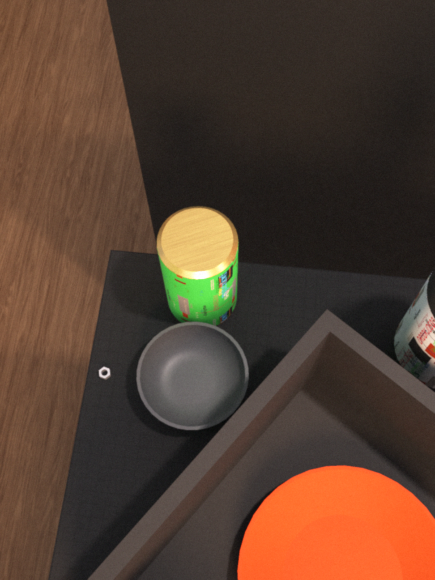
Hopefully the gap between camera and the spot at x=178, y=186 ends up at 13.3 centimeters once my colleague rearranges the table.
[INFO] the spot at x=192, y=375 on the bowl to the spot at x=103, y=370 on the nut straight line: 8.2 centimeters.
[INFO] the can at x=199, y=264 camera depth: 56.1 centimeters.
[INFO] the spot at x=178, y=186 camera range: 91.3 centimeters.
